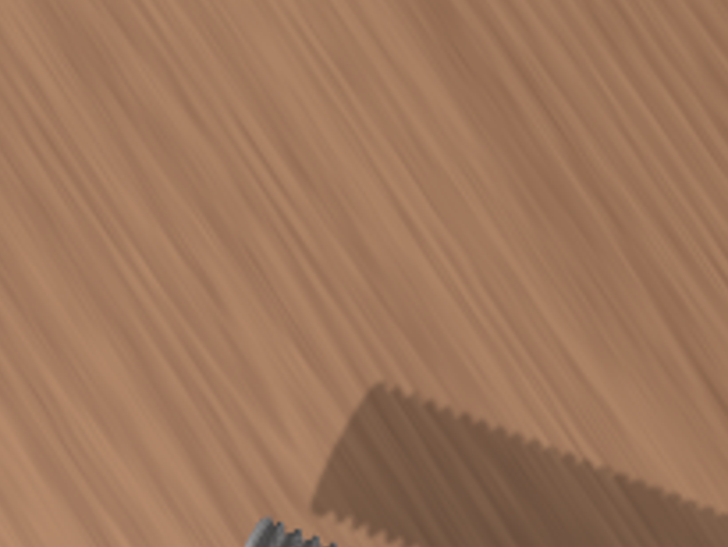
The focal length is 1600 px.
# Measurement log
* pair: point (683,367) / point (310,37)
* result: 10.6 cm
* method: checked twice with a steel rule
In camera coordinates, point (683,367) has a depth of 33.2 cm.
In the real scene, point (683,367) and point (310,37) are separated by 10.6 cm, point to point.
